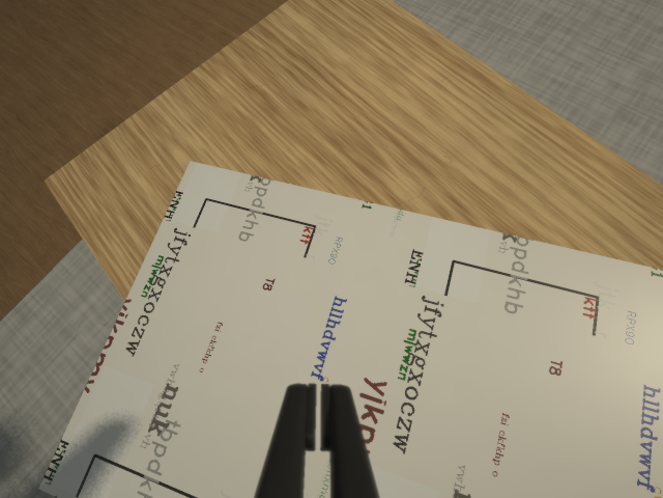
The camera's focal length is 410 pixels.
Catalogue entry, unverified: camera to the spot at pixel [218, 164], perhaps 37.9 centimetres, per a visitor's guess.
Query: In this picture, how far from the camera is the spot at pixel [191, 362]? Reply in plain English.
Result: Maybe 23 centimetres.
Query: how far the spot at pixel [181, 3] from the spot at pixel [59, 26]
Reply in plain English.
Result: They're about 52.1 centimetres apart.
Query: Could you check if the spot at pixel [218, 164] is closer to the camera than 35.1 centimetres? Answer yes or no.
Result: Yes
